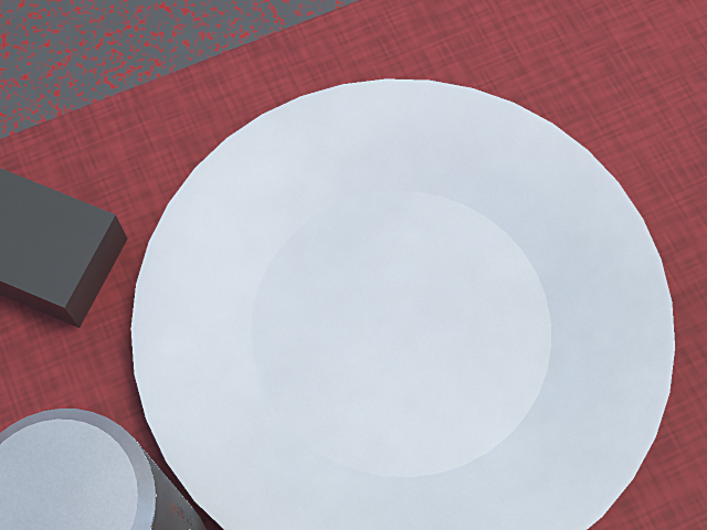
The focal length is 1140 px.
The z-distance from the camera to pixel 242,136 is 47.5 cm.
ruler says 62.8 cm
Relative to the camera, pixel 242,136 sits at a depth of 62.8 cm.
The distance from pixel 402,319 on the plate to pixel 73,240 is 17.8 cm.
